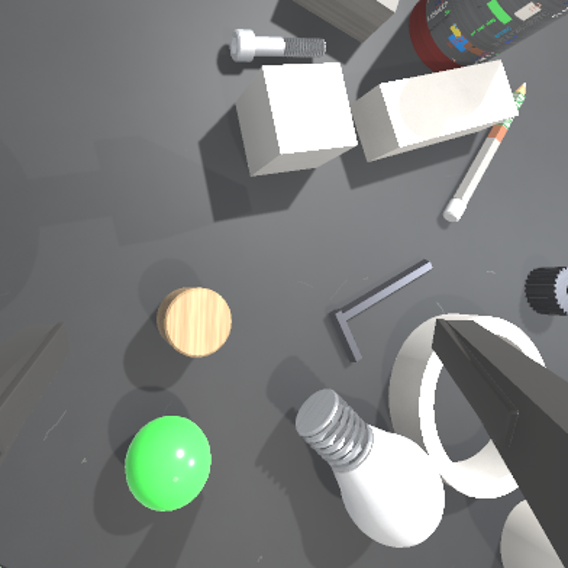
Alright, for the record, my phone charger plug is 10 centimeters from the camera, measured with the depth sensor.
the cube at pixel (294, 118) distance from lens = 18 centimeters
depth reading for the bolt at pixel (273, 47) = 21 centimeters
